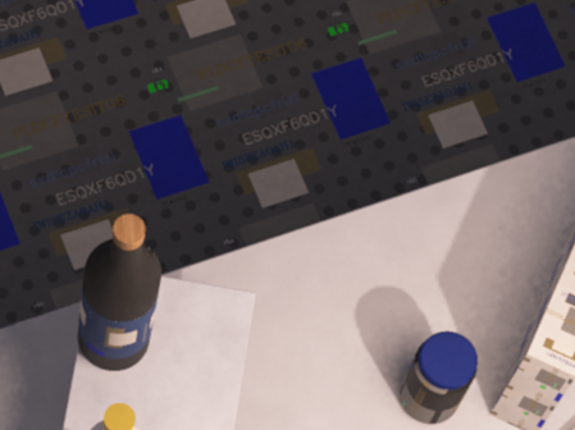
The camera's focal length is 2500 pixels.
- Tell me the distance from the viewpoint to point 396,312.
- approximately 2.79 m
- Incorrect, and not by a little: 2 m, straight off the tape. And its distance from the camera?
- 2 m
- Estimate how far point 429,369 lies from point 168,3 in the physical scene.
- approximately 1.04 m
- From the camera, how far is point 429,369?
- approximately 1.89 m
